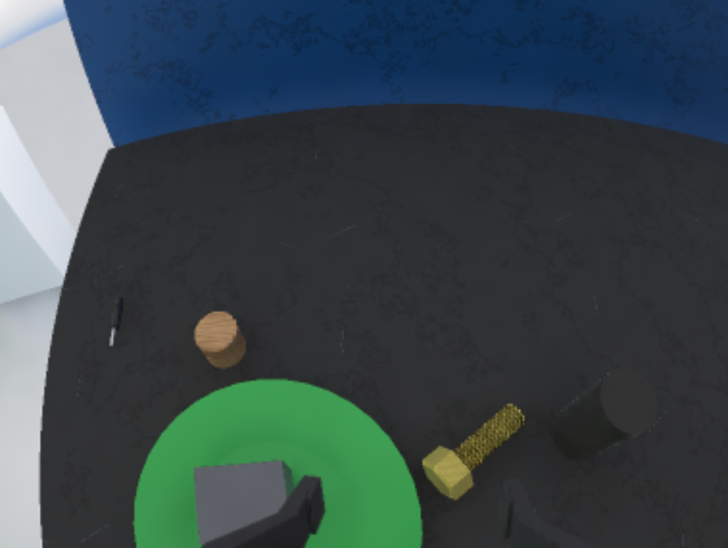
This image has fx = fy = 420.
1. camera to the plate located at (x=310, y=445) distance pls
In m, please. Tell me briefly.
It's roughly 0.277 metres from the lens.
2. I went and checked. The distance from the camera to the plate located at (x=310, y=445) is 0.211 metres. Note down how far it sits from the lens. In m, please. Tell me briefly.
That's 0.211 metres.
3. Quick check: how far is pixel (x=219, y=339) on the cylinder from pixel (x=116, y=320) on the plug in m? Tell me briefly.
Straight line: 0.093 metres.
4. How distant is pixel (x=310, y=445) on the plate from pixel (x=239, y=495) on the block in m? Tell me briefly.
0.051 metres
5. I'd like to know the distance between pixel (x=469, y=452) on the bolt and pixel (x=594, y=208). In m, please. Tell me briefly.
It comes to 0.257 metres.
